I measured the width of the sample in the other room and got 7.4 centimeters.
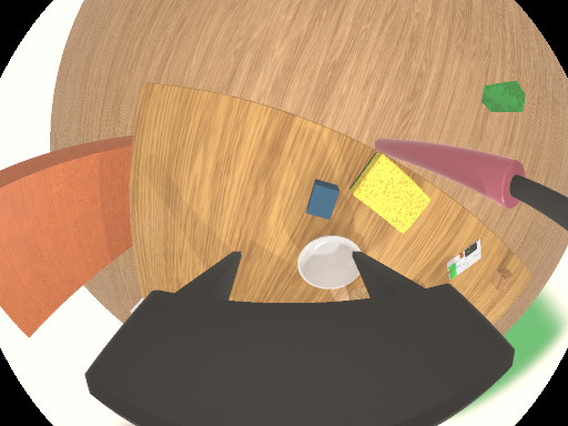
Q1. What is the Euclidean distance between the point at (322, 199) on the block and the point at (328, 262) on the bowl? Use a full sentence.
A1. The direct distance between the point at (322, 199) on the block and the point at (328, 262) on the bowl works out to 11.4 centimeters.

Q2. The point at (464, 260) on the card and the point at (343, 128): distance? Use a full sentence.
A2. The distance from the point at (464, 260) on the card to the point at (343, 128) is 88.7 centimeters.

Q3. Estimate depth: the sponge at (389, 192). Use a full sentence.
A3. The z-distance from the camera to the sponge at (389, 192) is 20.9 centimeters.

